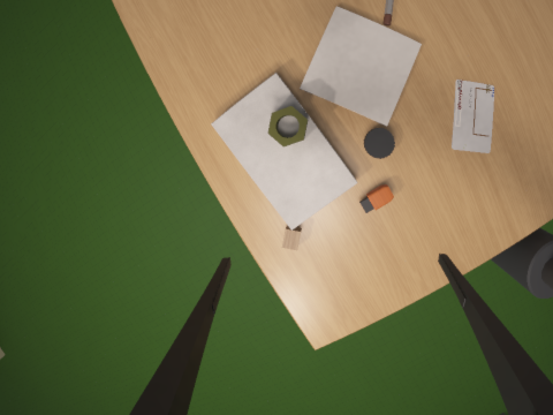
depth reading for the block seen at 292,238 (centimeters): 41.9
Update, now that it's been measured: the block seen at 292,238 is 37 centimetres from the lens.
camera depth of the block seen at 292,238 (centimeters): 37
